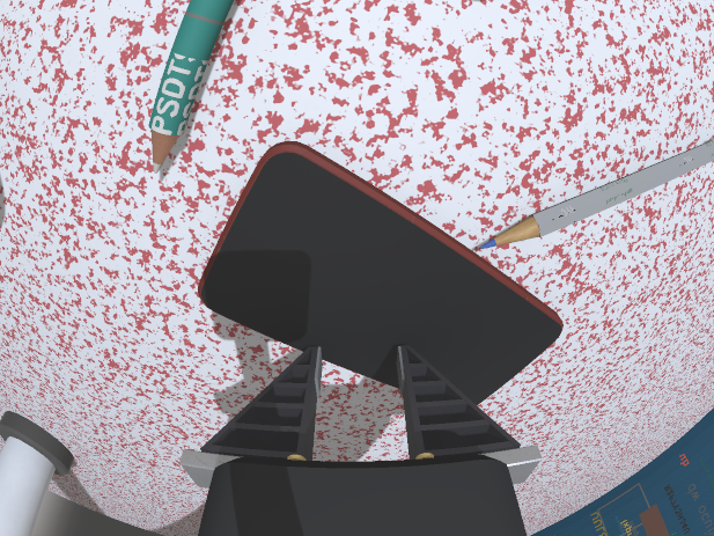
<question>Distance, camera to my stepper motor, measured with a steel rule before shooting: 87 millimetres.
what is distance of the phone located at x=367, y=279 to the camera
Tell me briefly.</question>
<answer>Roughly 127 millimetres from the viewpoint.</answer>
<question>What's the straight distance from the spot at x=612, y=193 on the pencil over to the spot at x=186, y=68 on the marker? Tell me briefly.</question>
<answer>My estimate is 151 millimetres.</answer>
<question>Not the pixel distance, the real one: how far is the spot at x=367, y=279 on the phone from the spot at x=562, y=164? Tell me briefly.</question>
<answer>85 millimetres</answer>
